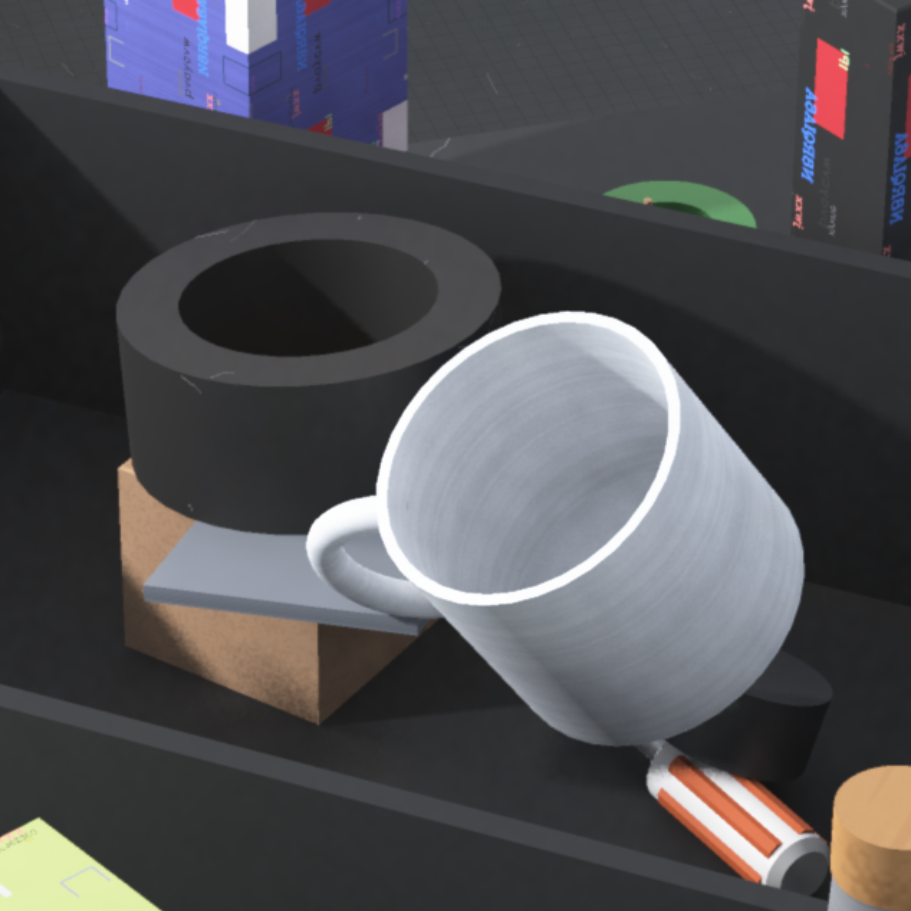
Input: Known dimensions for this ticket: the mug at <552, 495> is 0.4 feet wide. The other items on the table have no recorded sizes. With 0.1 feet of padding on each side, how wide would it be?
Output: 0.6 feet
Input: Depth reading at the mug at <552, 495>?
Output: about 4.9 feet
